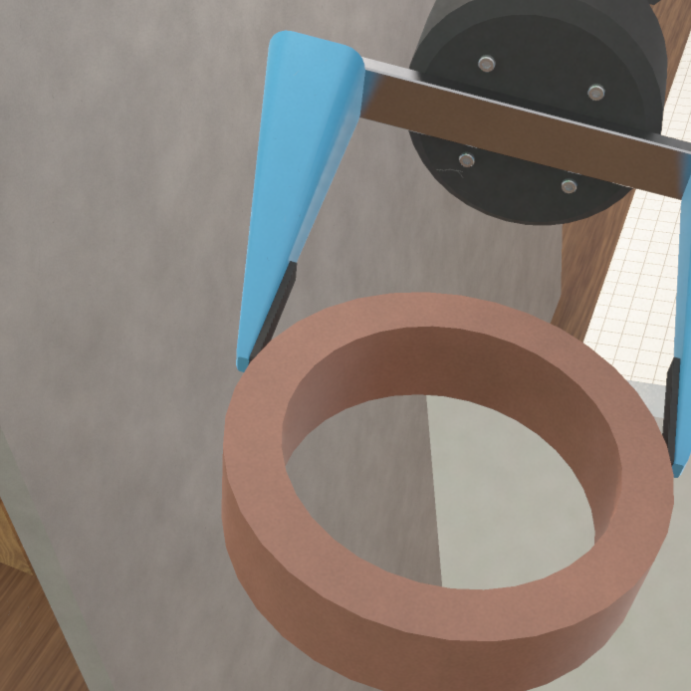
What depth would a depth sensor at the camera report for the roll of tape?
227 mm.
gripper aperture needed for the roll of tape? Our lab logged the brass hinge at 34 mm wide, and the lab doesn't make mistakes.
95 mm.
